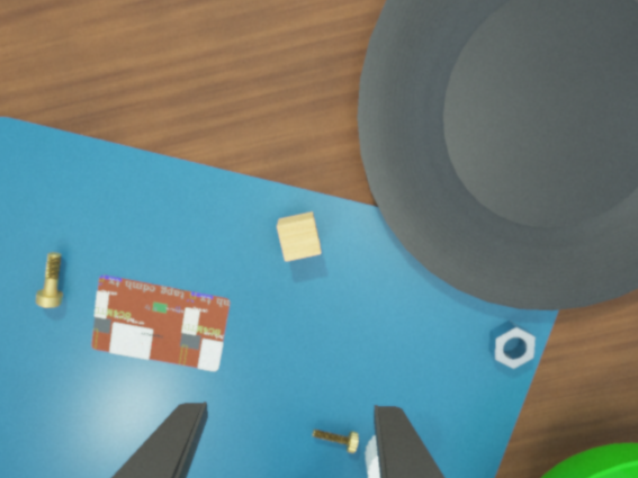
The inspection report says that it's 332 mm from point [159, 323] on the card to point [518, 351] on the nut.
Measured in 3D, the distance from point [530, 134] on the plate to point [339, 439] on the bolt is 326 mm.
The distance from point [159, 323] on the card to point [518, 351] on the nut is 332 mm.
